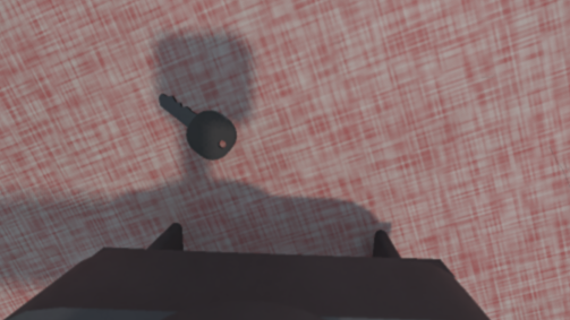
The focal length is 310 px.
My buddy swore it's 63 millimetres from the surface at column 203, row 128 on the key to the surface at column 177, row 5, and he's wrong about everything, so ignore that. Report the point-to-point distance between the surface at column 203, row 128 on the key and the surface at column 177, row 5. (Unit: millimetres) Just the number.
58

